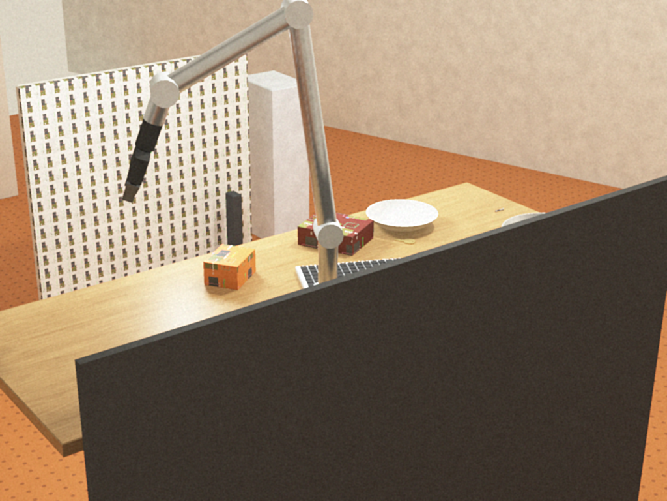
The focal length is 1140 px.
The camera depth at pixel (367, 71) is 21 feet.
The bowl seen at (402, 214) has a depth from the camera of 10 feet.
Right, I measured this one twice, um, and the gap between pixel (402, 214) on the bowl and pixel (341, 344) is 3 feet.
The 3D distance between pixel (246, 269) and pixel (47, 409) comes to 2 feet.
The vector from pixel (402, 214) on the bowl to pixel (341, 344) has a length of 3 feet.
